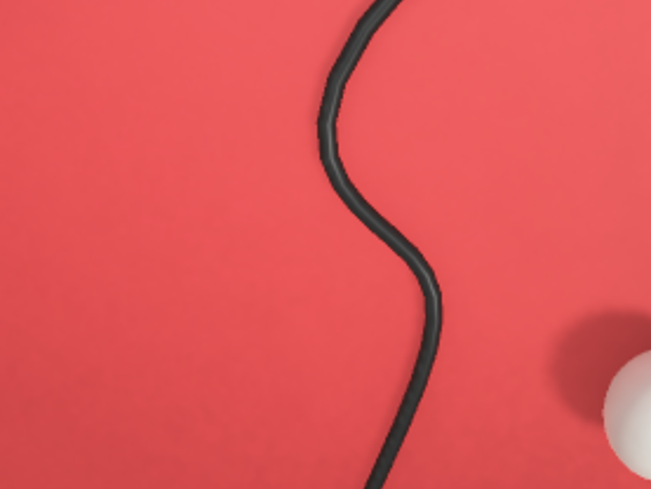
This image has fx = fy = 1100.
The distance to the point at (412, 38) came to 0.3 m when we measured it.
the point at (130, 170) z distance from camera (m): 0.32
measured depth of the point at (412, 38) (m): 0.3
